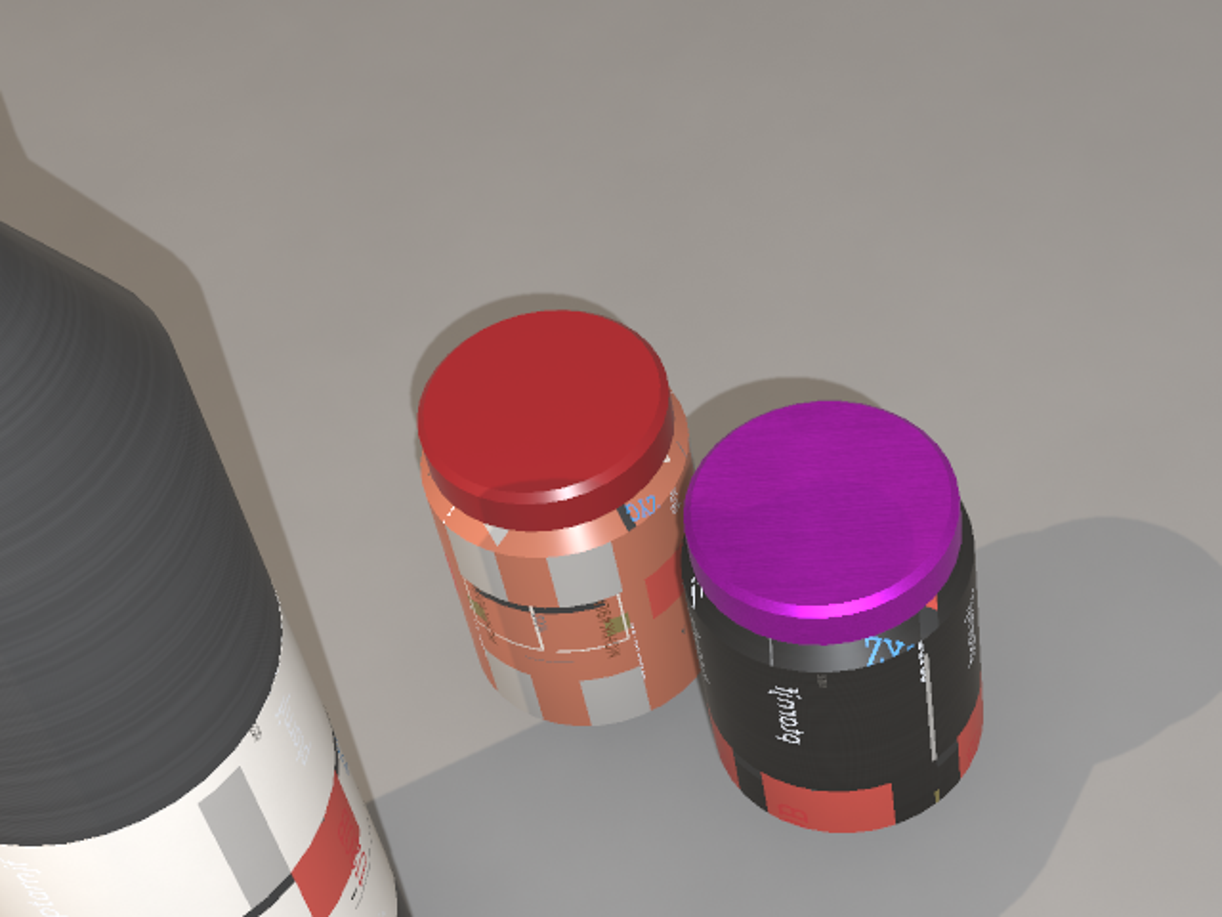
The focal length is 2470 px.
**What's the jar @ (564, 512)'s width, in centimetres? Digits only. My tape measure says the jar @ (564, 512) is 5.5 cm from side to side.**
5.5

